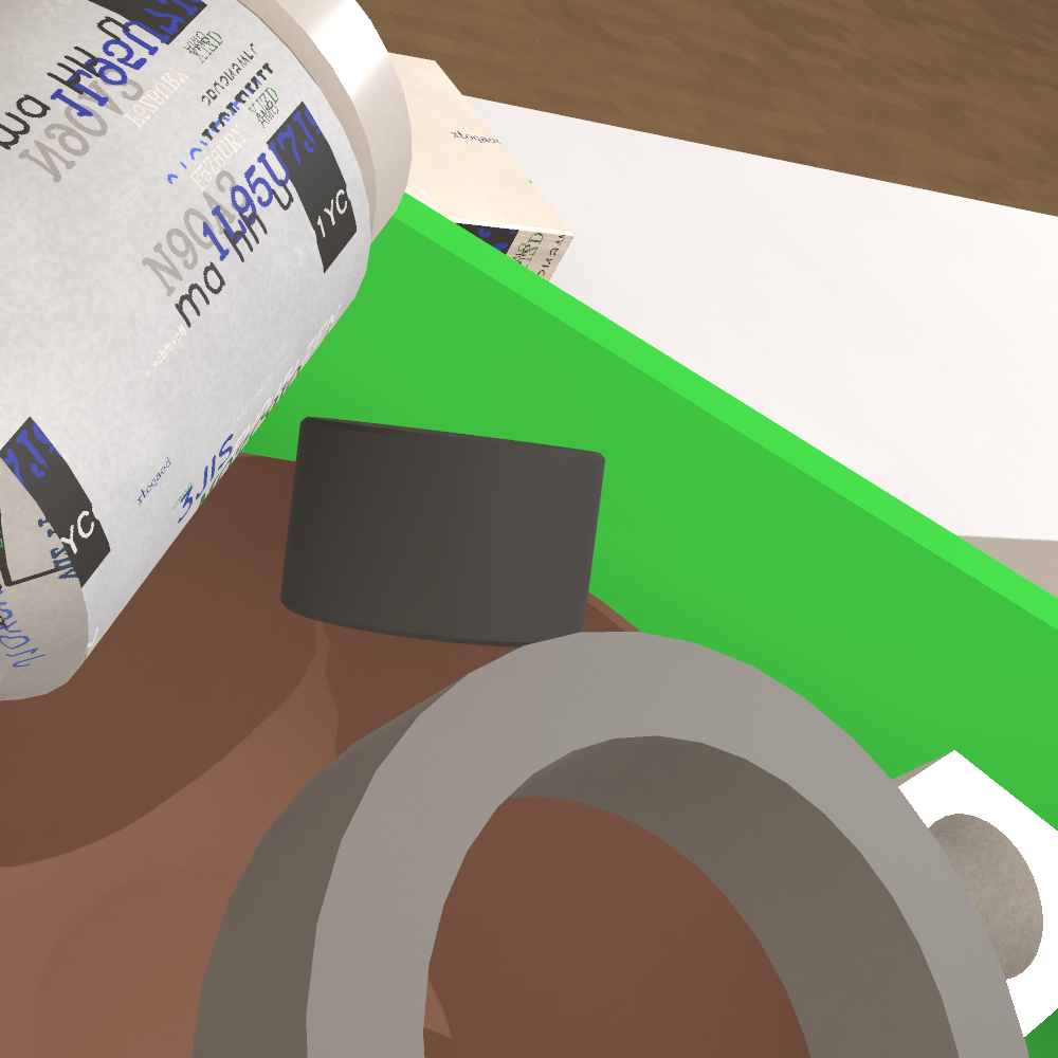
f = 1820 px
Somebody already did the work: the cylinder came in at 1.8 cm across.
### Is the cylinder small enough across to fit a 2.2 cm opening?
Yes.

